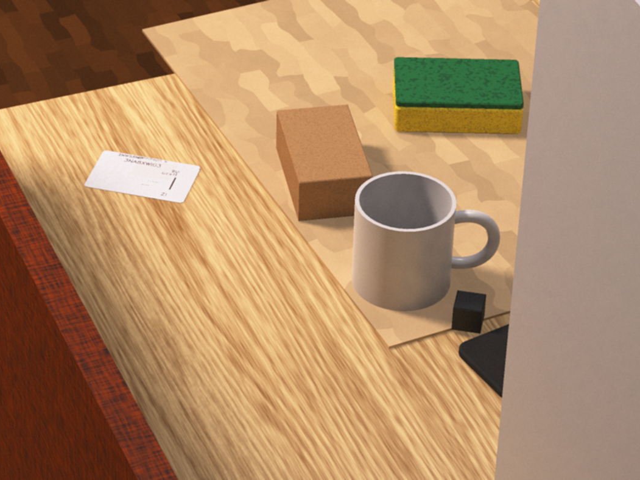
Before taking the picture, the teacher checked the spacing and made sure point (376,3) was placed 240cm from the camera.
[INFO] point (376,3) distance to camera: 240cm
